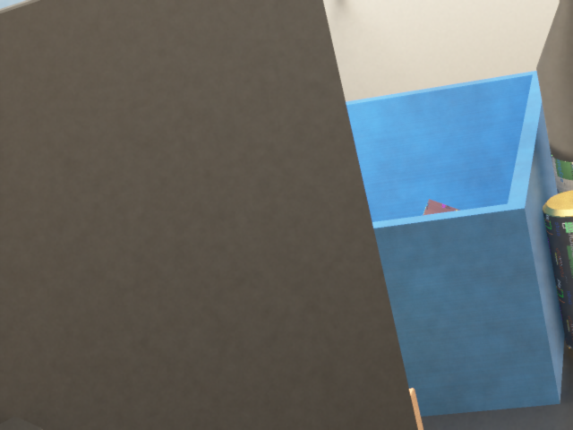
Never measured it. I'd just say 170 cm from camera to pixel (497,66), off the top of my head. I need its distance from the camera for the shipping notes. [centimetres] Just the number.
210.1
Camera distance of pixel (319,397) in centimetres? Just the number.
71.2
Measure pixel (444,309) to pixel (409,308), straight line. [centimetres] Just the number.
2.8
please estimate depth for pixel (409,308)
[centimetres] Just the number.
105.5
